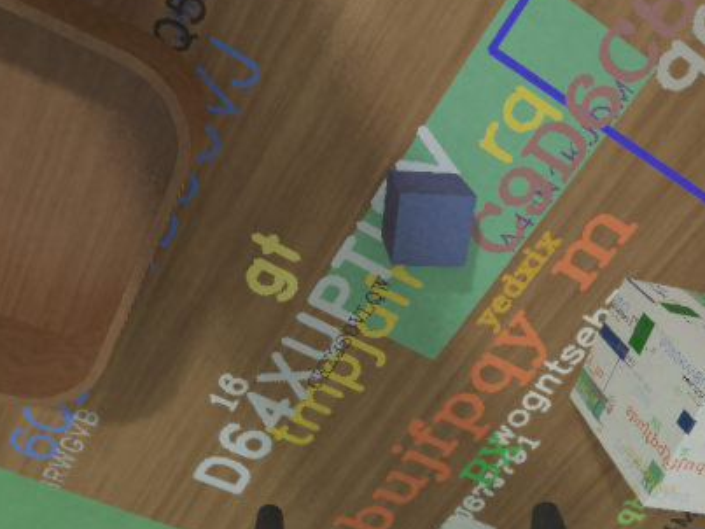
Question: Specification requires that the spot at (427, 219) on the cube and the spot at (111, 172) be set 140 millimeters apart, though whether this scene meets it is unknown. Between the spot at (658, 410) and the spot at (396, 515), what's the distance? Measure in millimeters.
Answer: About 147 millimeters apart.

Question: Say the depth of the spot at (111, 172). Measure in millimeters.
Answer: The camera is 229 millimeters from the spot at (111, 172).

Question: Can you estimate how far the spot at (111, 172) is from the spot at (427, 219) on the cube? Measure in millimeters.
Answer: I'd say 119 millimeters.

